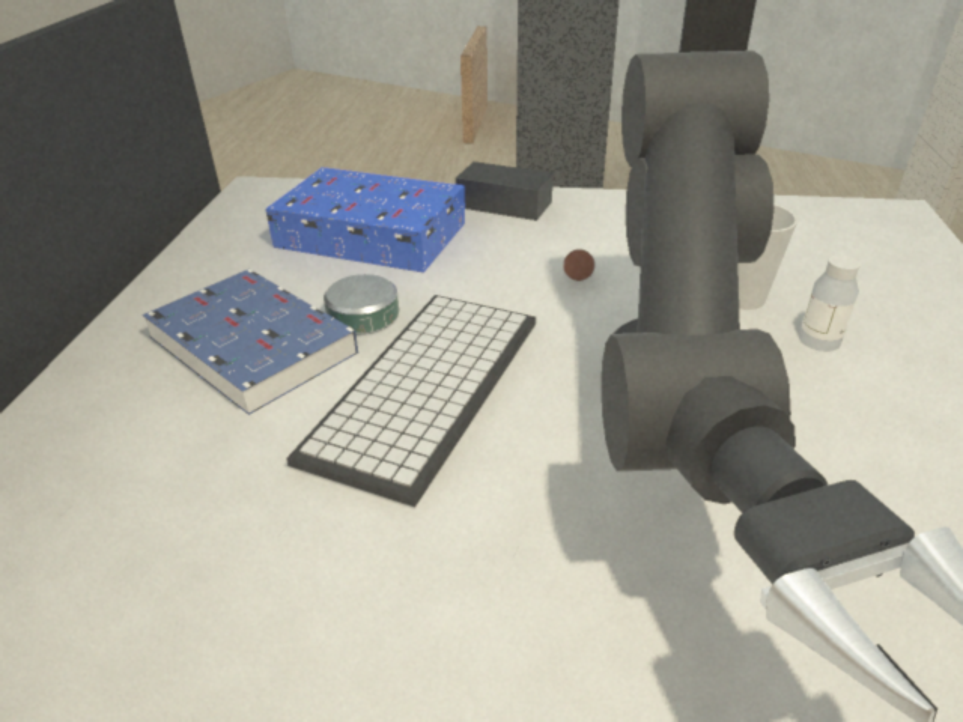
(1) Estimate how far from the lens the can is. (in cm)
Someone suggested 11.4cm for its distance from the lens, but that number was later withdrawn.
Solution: The can has a depth from the camera of 82cm.
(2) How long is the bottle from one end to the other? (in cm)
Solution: The overall length of the bottle works out to 10.4cm.
